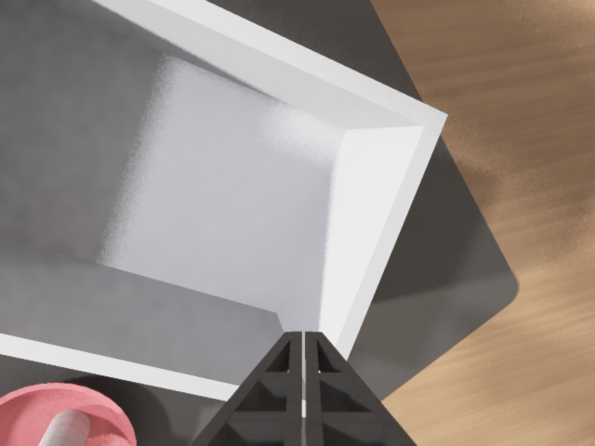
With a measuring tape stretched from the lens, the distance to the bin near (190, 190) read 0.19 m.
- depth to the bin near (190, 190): 0.19 m
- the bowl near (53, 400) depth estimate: 0.195 m
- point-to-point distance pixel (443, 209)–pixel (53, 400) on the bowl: 0.215 m
